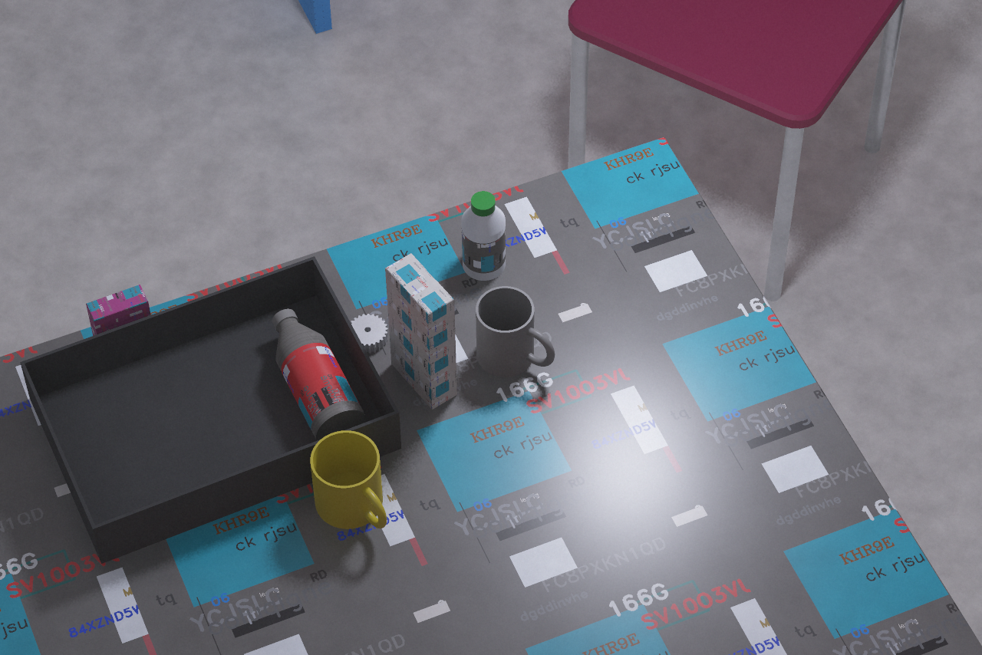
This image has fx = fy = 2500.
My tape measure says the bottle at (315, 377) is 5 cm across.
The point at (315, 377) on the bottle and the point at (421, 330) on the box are 12 cm apart.
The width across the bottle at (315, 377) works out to 5 cm.
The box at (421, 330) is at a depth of 228 cm.
